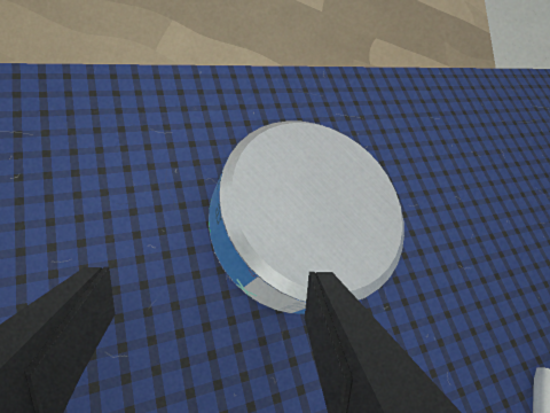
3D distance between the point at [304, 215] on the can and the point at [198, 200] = 5.5 cm
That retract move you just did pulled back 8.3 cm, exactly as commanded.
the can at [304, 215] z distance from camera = 14.2 cm
